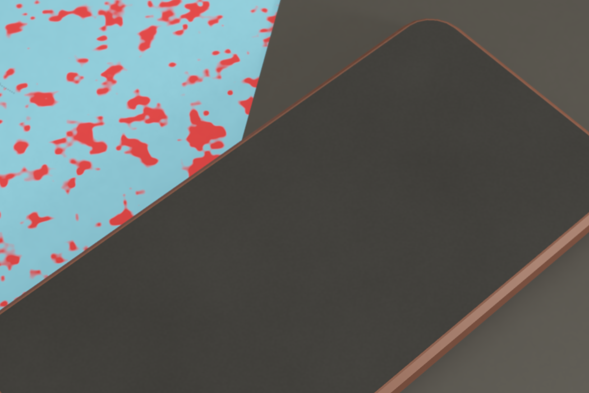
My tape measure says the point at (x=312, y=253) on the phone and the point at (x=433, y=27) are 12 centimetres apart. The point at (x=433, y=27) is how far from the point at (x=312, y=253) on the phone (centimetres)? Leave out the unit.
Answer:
12
